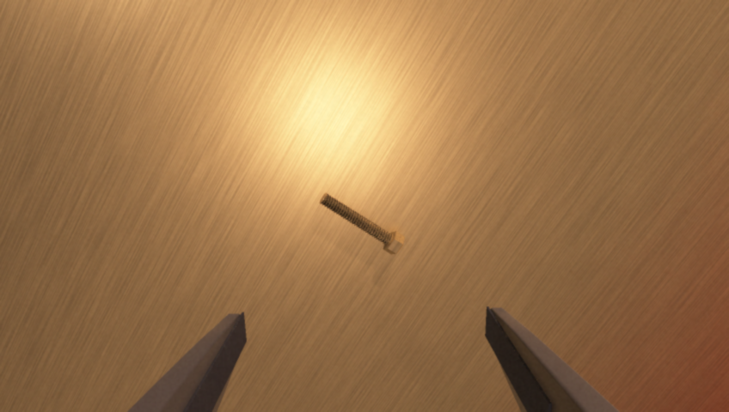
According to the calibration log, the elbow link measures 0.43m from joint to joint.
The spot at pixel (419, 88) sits 0.18m from the camera.
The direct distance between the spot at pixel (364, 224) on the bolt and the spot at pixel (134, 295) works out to 0.11m.
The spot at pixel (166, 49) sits 0.16m from the camera.
